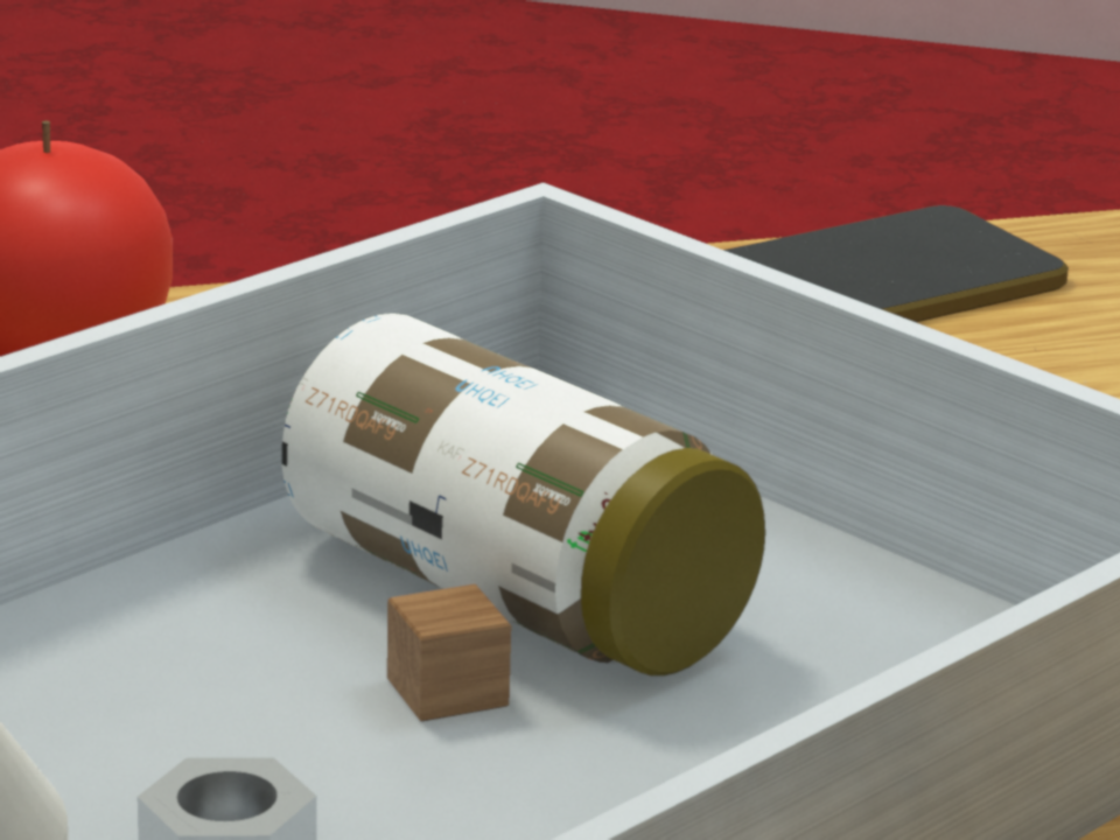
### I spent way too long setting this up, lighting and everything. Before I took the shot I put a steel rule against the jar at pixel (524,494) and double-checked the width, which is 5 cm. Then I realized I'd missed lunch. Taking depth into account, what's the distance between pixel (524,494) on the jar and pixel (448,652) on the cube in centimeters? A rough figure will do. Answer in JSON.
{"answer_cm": 4}

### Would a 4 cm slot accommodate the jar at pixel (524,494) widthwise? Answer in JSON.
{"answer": false}

